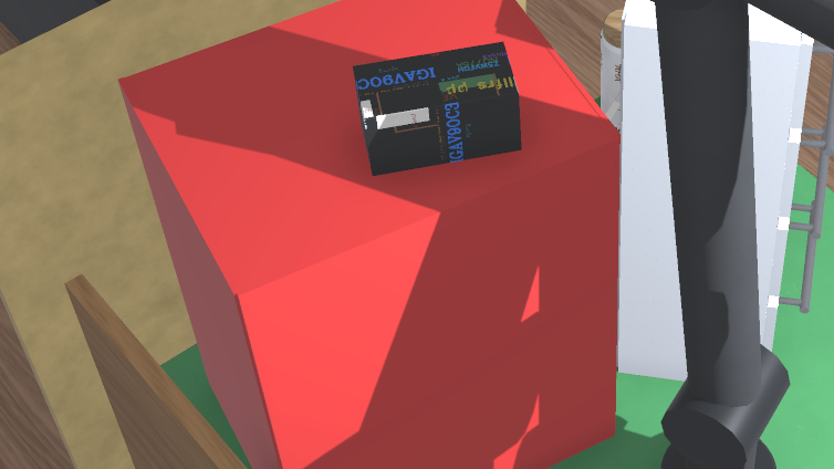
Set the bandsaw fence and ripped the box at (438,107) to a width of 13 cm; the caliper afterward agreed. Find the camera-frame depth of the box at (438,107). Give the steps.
Real size ≈ 13.0 cm (your figure)
Edges: (361, 121), (518, 95)
Apparent size = √((518 − 361)² + (121 − 95)²) = 159 px
Focal length ≈ 1700 px
Distance = focal length × real size / apparent size = 1700 × 13.0 / 159 = 139.0 cm
